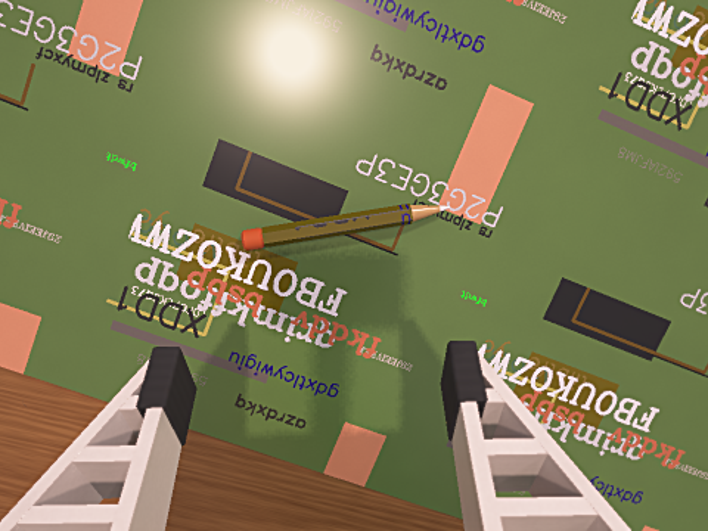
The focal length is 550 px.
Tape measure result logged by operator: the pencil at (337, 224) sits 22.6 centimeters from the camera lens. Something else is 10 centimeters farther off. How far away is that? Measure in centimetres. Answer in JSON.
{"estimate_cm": 32.6}

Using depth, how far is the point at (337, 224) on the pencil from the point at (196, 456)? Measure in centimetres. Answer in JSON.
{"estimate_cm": 12.5}

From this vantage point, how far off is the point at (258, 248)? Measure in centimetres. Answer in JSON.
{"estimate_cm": 22.8}

